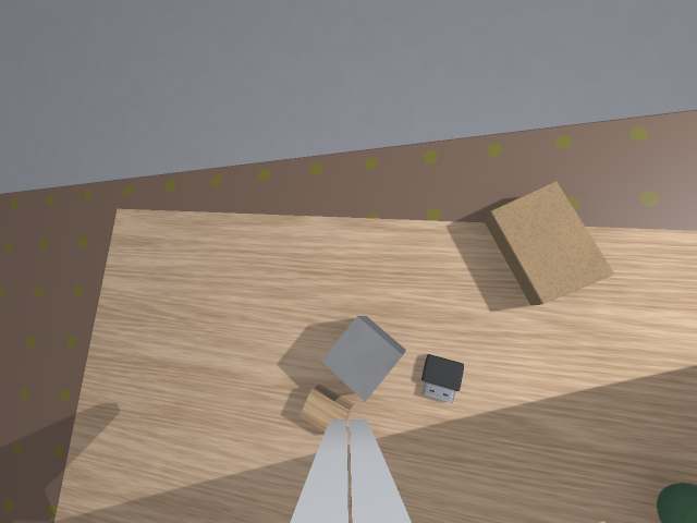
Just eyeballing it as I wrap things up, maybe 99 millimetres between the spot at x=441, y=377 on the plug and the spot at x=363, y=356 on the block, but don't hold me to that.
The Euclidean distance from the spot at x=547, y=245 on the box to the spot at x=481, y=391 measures 135 millimetres.
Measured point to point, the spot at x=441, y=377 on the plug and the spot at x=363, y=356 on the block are 75 millimetres apart.
